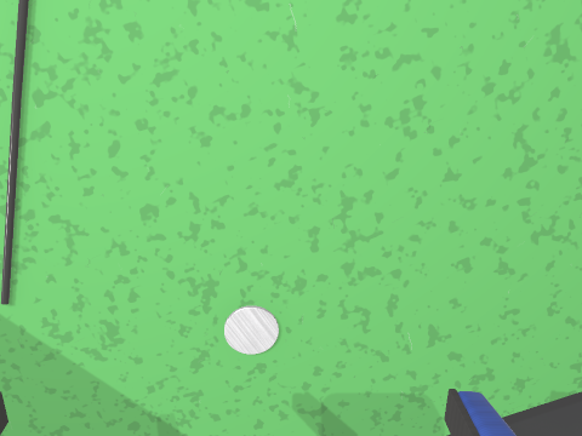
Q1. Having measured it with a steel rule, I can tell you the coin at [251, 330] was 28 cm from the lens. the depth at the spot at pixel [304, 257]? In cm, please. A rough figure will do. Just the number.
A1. 27

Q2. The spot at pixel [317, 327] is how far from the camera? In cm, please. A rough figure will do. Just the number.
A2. 29

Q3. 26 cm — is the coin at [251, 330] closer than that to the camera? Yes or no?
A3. No.

